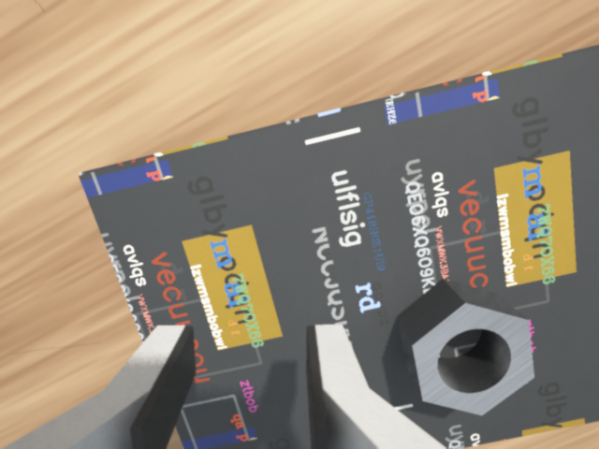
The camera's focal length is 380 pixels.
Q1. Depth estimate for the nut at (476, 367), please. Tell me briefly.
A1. Around 14.2cm.

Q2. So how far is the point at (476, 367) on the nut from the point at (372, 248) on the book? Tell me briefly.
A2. About 5.9cm, straight-line.

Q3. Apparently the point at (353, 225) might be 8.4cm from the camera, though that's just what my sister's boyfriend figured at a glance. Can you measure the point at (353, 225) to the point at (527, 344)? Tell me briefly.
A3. approx 6.9cm

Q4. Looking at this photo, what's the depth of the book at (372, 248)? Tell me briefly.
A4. The depth is 13.9cm.

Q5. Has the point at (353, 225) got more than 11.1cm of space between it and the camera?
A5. Yes

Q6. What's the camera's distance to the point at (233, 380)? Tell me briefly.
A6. That's 15.3cm.

